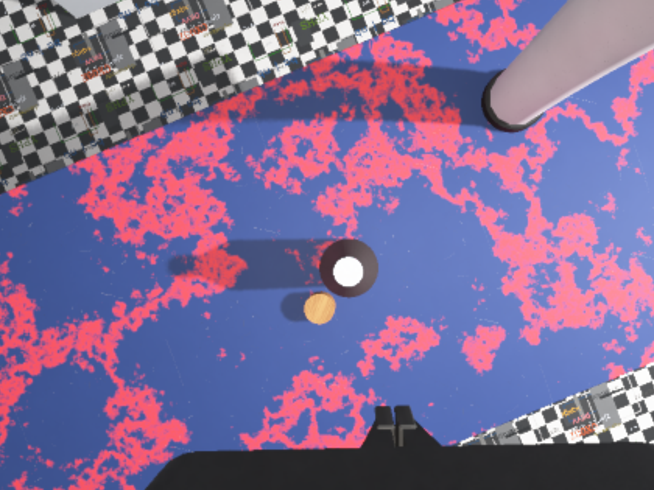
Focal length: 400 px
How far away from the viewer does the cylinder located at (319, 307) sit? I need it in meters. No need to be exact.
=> 0.57
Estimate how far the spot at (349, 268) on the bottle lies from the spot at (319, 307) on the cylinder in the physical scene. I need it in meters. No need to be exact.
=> 0.17
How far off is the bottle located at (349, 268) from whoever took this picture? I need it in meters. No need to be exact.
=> 0.41
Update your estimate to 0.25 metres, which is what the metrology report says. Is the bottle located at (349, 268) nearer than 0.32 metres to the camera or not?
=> yes
